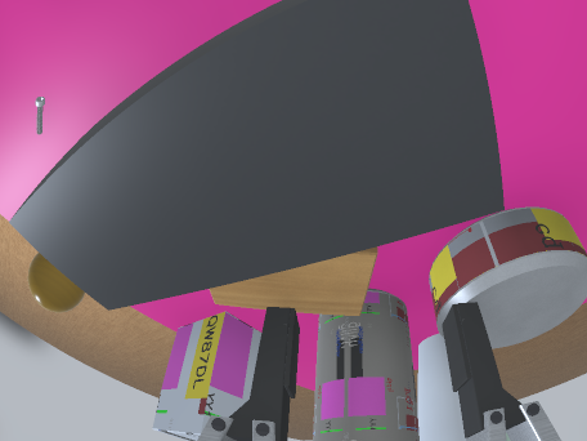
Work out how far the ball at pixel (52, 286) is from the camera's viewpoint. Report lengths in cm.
Approximately 16 centimeters
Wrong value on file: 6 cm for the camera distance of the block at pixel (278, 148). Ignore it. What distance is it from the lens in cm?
Approximately 5.6 centimeters
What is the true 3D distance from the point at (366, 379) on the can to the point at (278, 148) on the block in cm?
Approximately 12.3 centimeters
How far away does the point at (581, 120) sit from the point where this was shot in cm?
Approximately 9.1 centimeters
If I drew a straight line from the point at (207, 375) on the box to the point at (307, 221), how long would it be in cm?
Approximately 15.8 centimeters
